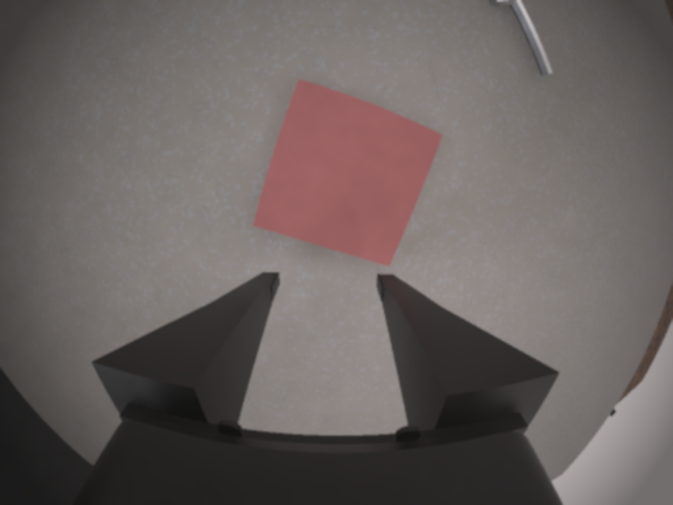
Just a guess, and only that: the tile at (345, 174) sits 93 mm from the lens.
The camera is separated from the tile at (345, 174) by 138 mm.
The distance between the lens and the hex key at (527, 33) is 107 mm.
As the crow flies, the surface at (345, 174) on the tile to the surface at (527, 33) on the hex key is 152 mm.
